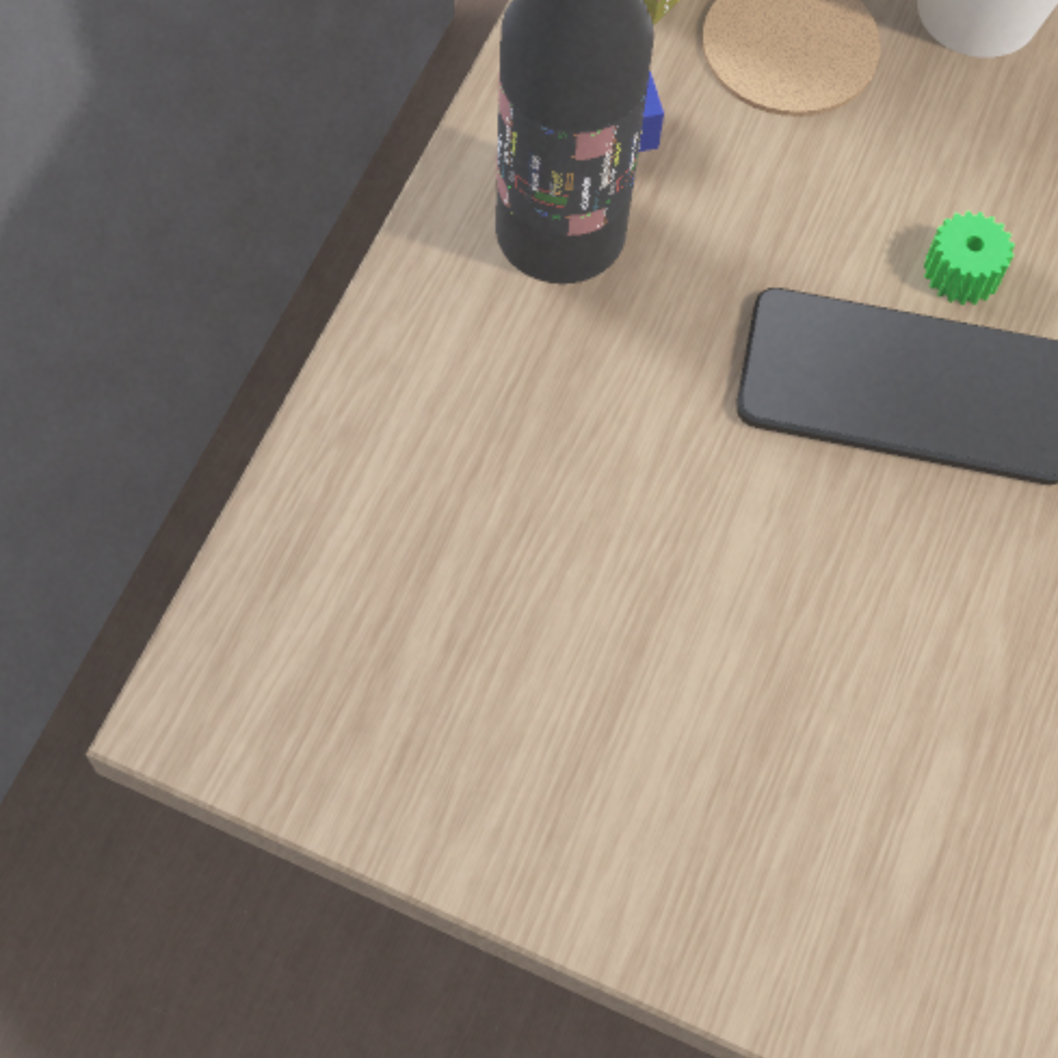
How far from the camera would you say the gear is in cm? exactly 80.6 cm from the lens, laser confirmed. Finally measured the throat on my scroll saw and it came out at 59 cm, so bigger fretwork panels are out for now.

80.6 cm

